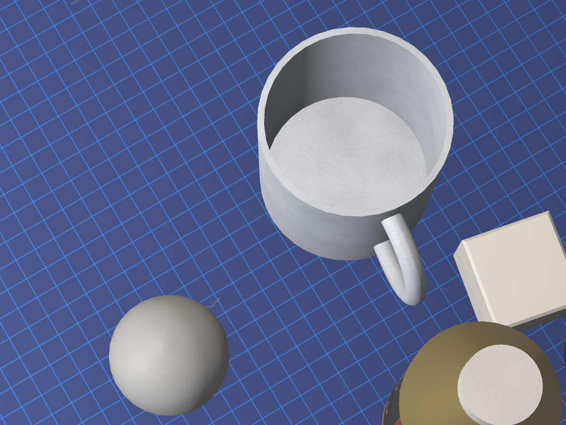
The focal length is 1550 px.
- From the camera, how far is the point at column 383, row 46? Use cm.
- 70.4 cm
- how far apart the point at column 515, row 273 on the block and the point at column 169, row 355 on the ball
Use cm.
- 16.7 cm
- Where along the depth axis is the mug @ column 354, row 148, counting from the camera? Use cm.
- 78.1 cm
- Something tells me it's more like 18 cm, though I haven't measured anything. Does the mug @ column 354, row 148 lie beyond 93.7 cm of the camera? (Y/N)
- N
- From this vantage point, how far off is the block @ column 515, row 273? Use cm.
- 73.1 cm
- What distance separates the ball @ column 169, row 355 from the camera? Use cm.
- 70.5 cm
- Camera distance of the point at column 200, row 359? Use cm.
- 71 cm
